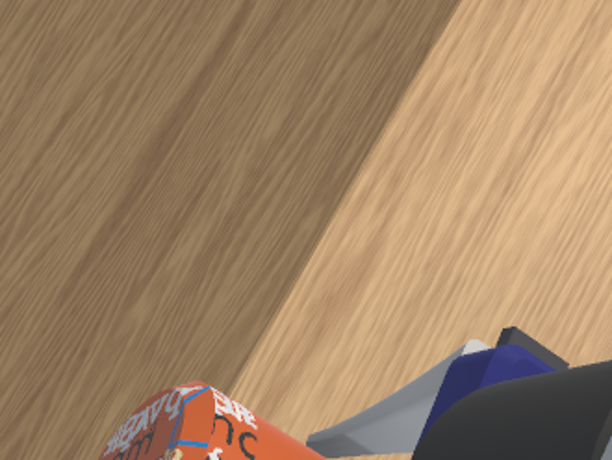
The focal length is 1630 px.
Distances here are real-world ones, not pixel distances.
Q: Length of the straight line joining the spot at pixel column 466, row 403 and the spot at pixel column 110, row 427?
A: 137.7 centimeters
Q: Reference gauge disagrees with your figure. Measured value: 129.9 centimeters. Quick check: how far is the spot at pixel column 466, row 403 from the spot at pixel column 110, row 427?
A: 129.9 centimeters
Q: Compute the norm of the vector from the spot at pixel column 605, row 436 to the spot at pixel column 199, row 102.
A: 144.1 centimeters
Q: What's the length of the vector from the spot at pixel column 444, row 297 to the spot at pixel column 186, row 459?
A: 40.1 centimeters
